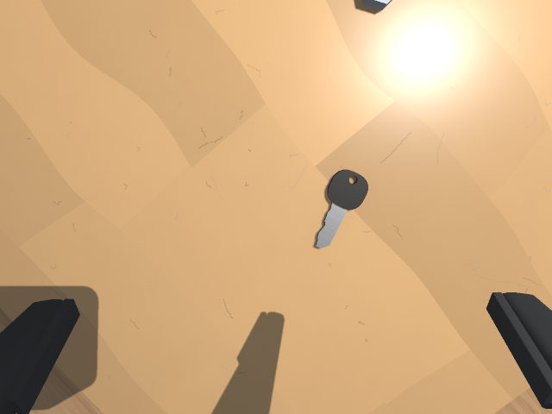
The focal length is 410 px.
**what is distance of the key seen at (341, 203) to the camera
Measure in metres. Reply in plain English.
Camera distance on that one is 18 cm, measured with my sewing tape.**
It's 0.18 metres away.

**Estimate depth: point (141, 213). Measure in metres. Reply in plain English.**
Depth: 0.183 metres.

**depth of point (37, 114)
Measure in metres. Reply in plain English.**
0.177 metres from the camera.

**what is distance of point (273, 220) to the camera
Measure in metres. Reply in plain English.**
That's 0.184 metres.

